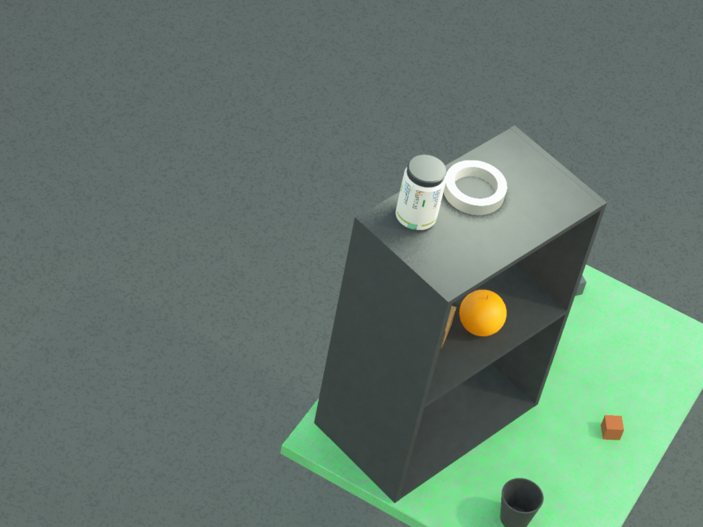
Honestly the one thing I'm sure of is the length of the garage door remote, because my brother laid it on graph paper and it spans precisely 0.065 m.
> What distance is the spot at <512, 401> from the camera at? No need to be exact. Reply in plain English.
Measured from the camera, the spot at <512, 401> is 3.7 m away.
